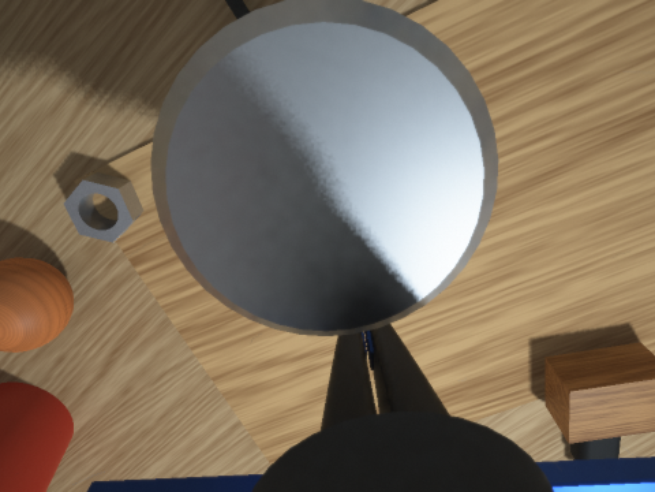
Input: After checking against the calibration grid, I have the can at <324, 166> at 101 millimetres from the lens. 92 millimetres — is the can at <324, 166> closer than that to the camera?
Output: No
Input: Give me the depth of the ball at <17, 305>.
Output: 237 millimetres
